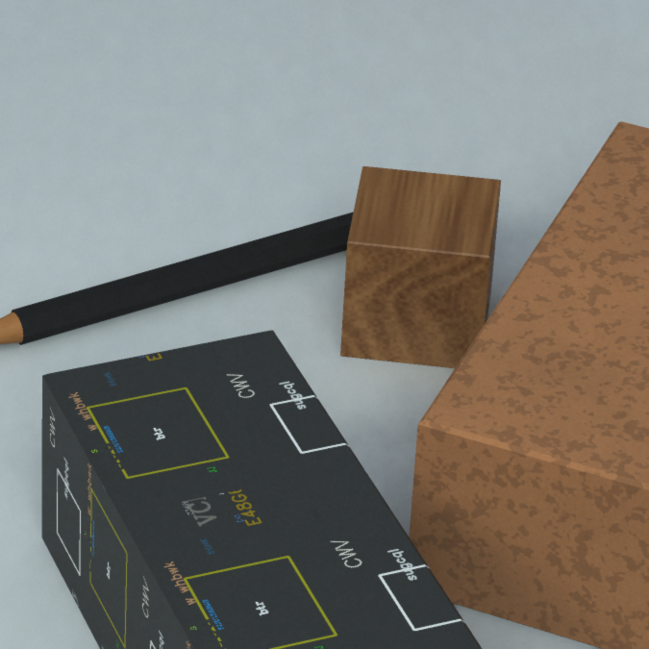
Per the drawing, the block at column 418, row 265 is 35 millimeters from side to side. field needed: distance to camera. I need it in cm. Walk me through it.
Actual size = 3.5 cm, as given
Opposite edges: (346, 261), (492, 275)
Size in the image = sqrt((492 - 346)^2 + (275 - 261)^2) = 147 px
Focal length ≈ 3570 px
Depth = focal length * actual size / size in the image = 3570 * 3.5 / 147 = 85.0 cm
